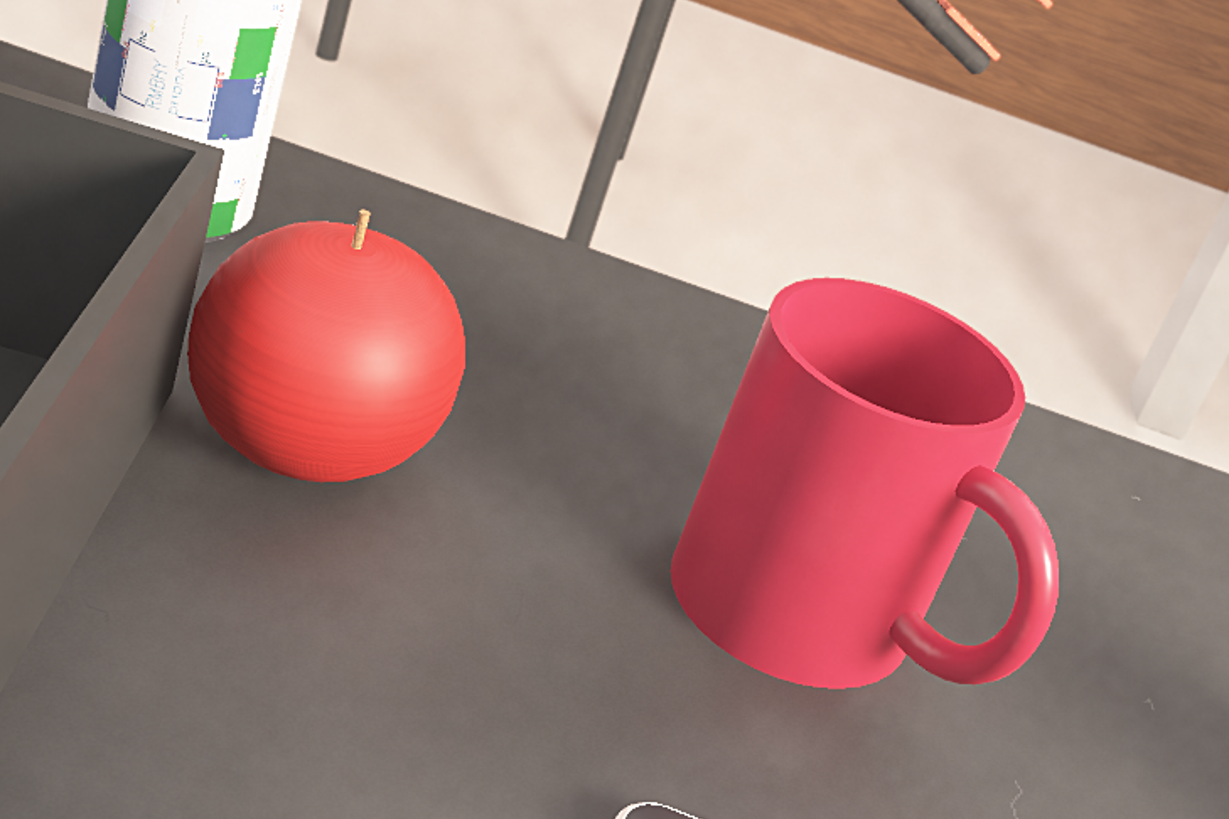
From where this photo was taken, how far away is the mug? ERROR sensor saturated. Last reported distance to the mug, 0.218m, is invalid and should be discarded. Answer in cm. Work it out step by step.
Physical span ≈ 9.4 cm
Edges: (720, 438), (1058, 569)
Span in the image = sqrt((1058 - 720)^2 + (569 - 438)^2) = 362 px
Focal length ≈ 1790 px
Distance = focal length * physical span / span in the image = 1790 * 9.4 / 362 = 46.5 cm
